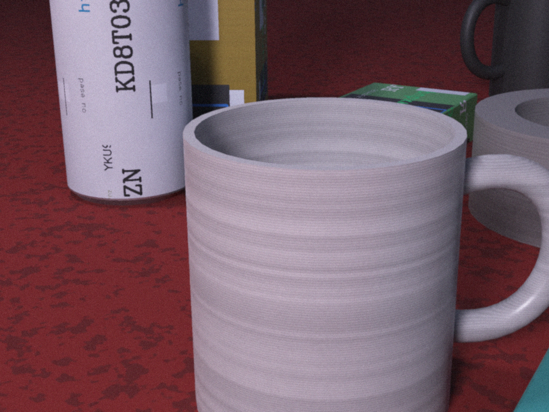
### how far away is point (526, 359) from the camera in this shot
27.7 centimetres

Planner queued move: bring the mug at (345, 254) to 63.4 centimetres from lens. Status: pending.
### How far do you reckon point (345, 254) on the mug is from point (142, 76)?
22.2 centimetres

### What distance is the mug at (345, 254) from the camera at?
20.4 centimetres

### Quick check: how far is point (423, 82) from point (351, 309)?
51.4 centimetres

